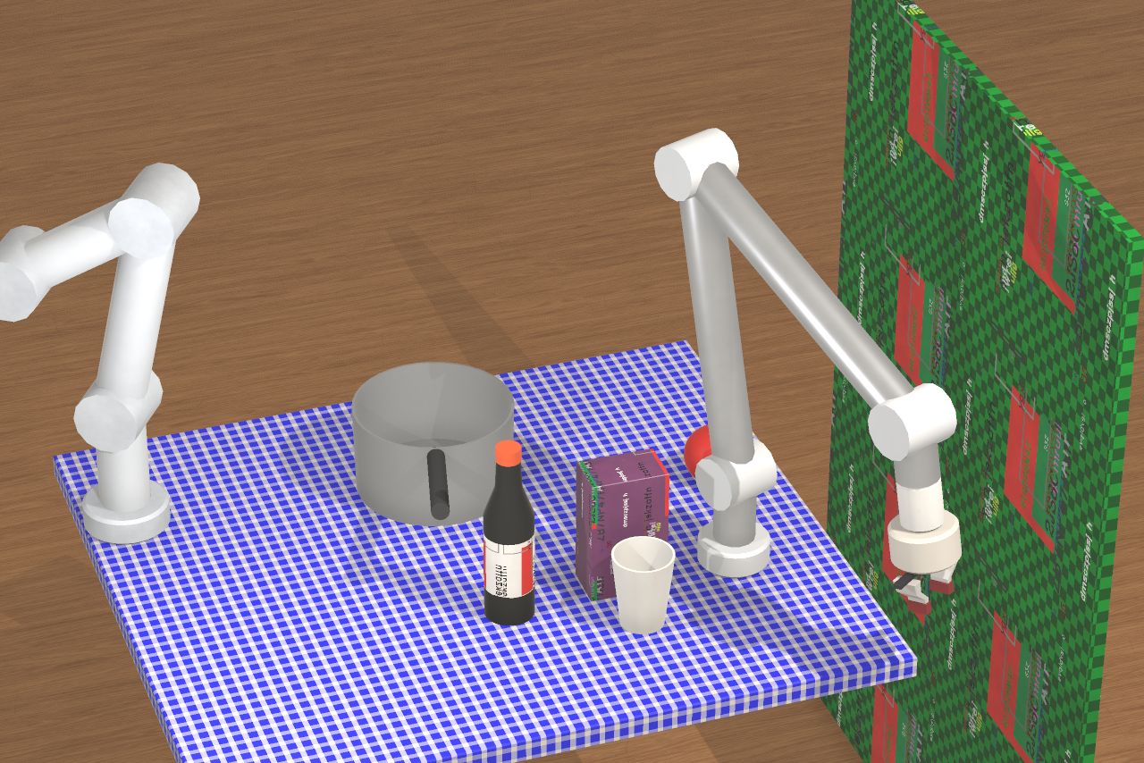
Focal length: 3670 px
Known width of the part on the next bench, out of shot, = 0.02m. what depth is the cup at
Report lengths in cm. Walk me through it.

Real size ≈ 6.3 cm
Endpoints: (615, 585), (669, 585)
Size in pixels = 669 - 615 = 54 px
Depth = focal length * real size / size in pixels = 3670 * 6.3 / 54 = 428.2 cm
